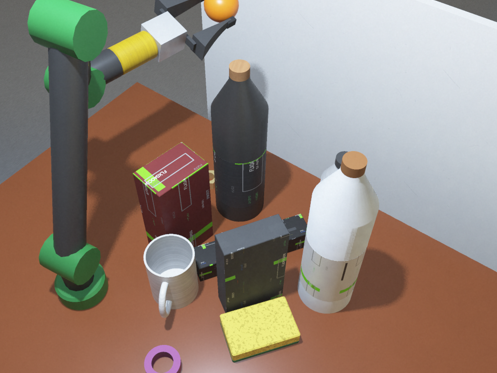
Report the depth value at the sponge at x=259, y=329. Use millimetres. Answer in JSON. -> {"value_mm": 826}
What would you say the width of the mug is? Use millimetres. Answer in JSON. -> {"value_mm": 72}
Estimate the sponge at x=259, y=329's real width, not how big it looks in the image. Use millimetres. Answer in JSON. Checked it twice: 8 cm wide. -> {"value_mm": 80}
